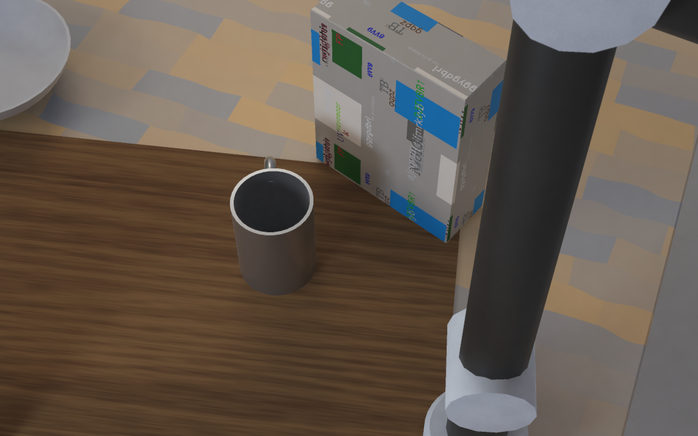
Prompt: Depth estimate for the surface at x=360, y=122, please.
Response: The camera is 90cm from the surface at x=360, y=122.

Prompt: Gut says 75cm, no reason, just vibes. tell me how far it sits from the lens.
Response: Looks like 90cm.

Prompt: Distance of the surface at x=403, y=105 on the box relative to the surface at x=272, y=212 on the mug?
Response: Around 16.1cm, point to point.

